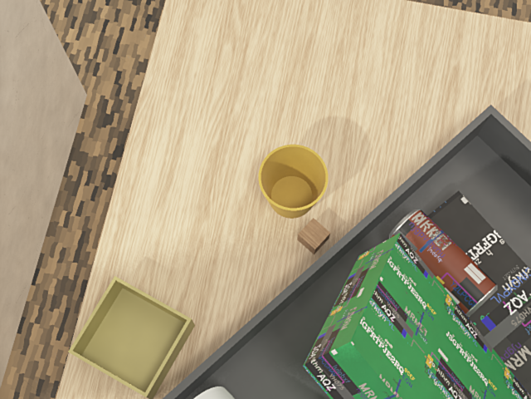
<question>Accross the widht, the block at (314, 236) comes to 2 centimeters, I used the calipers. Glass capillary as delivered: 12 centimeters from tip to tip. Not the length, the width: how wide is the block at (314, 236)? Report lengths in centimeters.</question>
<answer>2 cm</answer>
